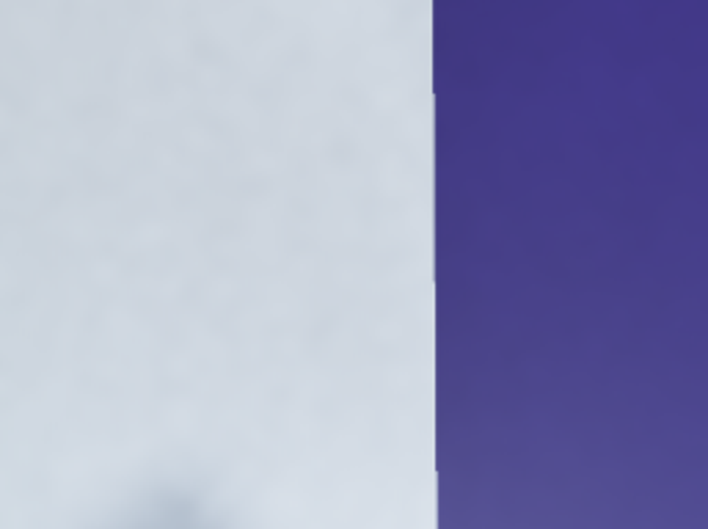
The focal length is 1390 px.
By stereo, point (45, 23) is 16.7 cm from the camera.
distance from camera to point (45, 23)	16.7 cm
